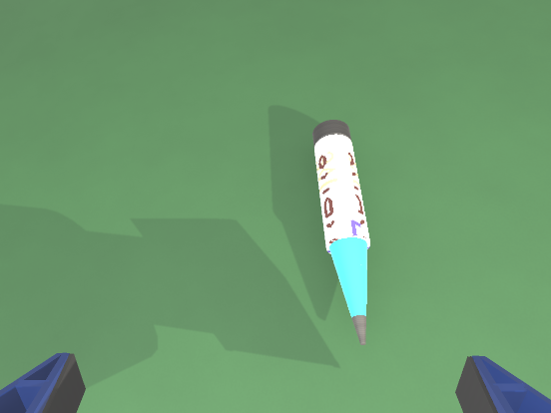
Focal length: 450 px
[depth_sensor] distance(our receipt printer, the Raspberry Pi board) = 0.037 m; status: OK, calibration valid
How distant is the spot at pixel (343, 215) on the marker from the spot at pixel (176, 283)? ~0.082 m.
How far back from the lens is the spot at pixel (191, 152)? ~0.246 m.
